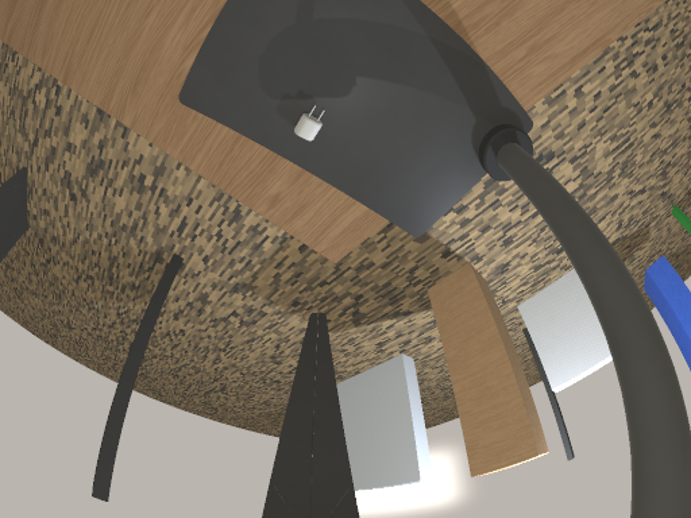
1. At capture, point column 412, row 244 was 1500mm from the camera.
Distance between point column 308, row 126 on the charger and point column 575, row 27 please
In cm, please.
about 42.3 centimeters
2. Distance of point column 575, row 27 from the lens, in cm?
about 23.5 centimeters
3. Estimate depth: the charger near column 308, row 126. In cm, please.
about 33.8 centimeters
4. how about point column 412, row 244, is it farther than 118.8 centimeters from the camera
yes
